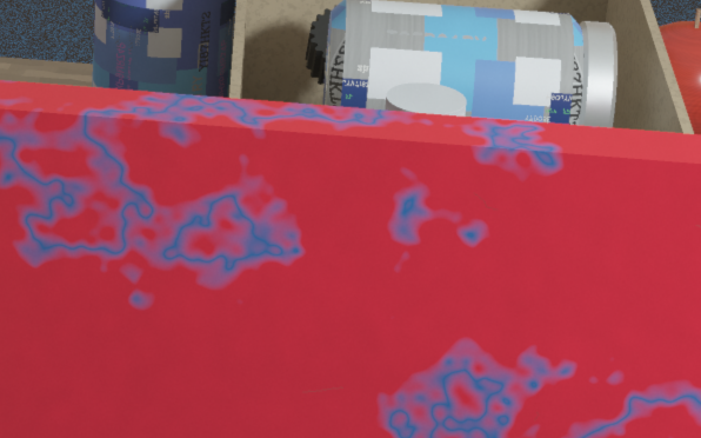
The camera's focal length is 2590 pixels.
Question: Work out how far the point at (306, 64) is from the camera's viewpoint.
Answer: It's roughly 139.3 centimetres from the lens.

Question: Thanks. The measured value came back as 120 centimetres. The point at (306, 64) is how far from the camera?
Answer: You said it's 120 centimetres.

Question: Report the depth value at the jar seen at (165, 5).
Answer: It's 111.8 centimetres away.

